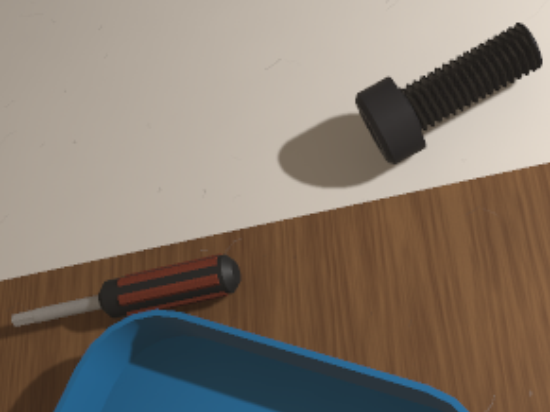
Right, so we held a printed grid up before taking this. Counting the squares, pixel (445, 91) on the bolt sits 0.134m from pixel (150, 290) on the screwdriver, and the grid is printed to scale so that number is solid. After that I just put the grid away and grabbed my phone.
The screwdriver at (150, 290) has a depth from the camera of 0.313m.
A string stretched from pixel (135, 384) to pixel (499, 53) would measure 0.186m.
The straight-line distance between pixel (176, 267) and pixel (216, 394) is 0.051m.
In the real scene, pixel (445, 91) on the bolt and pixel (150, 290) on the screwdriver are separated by 0.134m, point to point.
